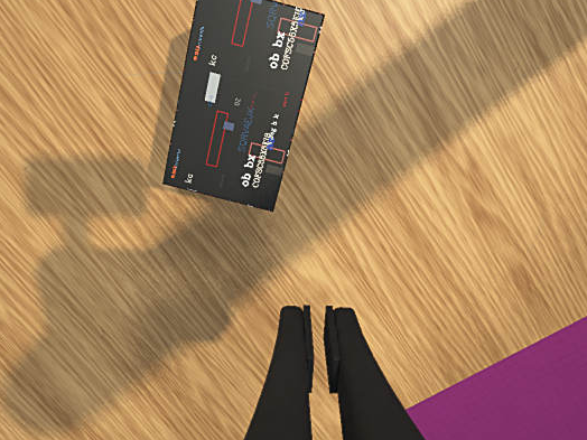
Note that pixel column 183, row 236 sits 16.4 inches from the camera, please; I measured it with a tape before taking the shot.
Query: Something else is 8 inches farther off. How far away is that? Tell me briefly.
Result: That comes to 24.4 inches.
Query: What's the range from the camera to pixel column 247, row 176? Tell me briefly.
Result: The camera is separated from pixel column 247, row 176 by 11.1 inches.
